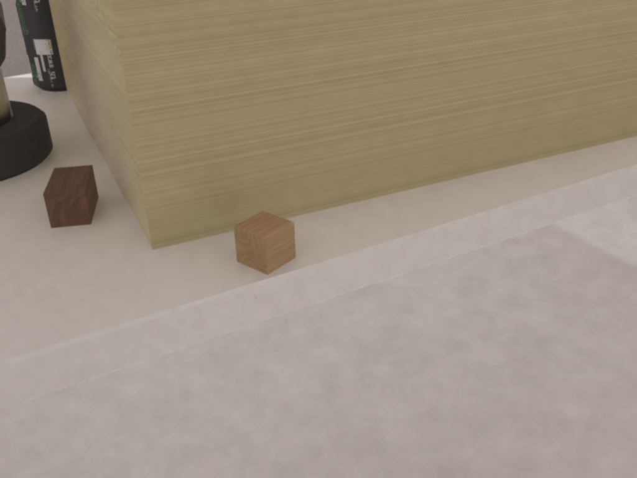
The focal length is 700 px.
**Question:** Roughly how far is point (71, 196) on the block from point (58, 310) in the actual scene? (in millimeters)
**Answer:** 110

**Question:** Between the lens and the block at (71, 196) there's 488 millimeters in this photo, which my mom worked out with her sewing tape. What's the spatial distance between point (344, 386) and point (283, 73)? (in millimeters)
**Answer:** 910

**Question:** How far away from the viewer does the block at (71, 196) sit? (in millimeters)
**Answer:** 488

